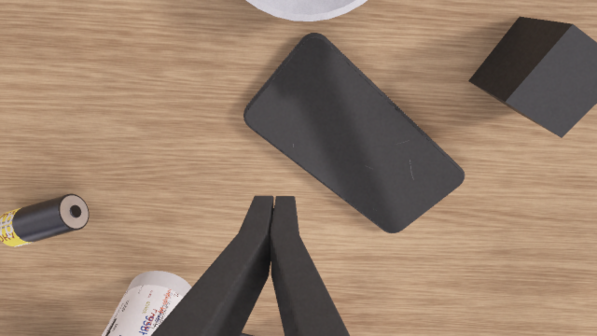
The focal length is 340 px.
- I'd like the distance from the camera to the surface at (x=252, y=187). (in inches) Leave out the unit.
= 9.5
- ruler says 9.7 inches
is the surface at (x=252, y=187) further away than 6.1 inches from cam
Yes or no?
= yes
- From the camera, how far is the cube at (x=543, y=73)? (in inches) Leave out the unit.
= 6.5
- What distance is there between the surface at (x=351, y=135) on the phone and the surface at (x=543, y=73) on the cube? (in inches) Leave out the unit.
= 4.1
